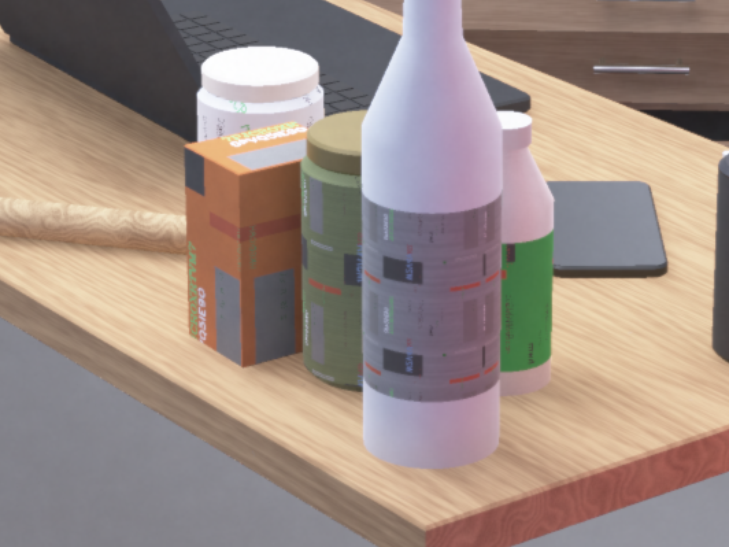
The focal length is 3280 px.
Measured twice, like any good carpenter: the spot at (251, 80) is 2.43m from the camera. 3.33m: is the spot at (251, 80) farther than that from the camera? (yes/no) No.
